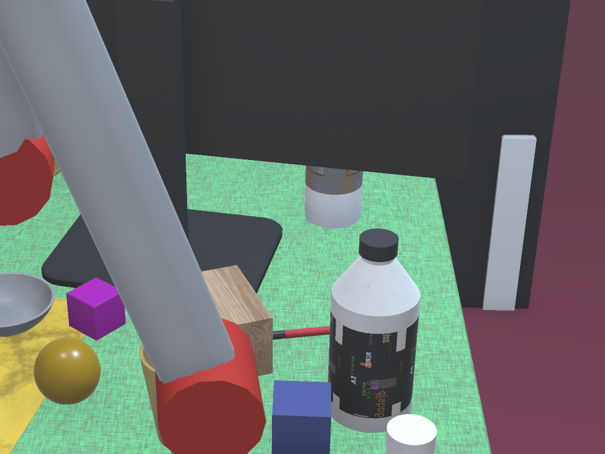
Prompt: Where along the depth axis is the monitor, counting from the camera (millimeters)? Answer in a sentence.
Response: The distance from the camera to the monitor is 1136 millimetres.

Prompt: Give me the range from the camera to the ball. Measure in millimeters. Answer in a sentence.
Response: The ball has a depth from the camera of 1004 millimetres.

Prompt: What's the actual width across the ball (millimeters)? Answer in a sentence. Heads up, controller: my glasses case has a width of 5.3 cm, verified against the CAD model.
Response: Width-wise, the ball comes in at 55 millimetres.

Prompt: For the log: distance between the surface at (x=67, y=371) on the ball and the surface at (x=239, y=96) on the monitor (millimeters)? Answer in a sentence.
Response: Taking depth into account, the surface at (x=67, y=371) on the ball and the surface at (x=239, y=96) on the monitor are 315 millimetres apart.

